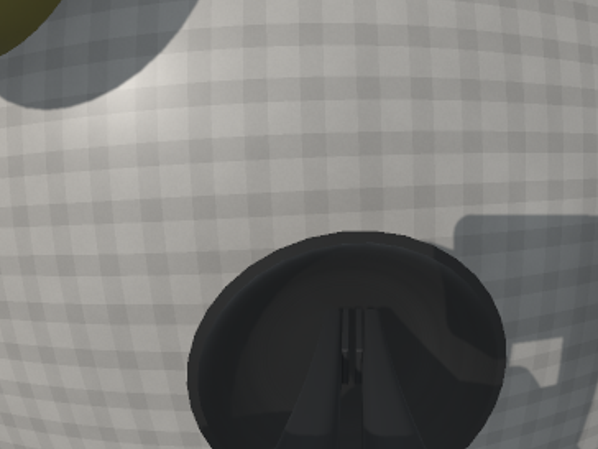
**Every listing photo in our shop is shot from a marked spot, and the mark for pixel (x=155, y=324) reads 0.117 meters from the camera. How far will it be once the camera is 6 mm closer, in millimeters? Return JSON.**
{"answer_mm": 111}

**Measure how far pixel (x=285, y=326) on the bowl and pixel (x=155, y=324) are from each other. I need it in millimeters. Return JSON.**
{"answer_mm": 39}

